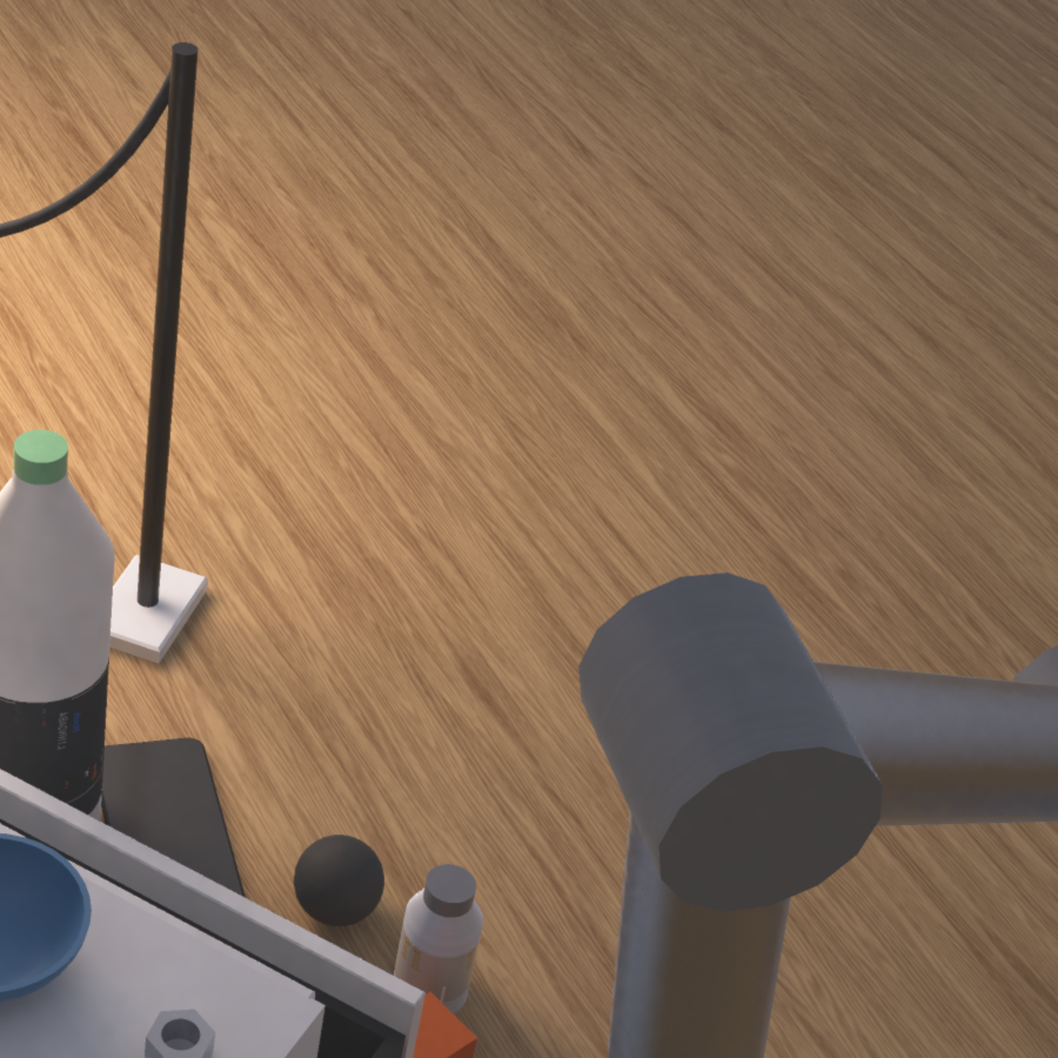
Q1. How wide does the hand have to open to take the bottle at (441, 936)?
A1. 5 cm

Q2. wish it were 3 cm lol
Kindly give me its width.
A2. 5 cm

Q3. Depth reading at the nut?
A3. 98 cm

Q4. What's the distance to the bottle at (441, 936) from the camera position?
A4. 134 cm

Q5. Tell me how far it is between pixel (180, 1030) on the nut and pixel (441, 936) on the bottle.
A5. 38 cm

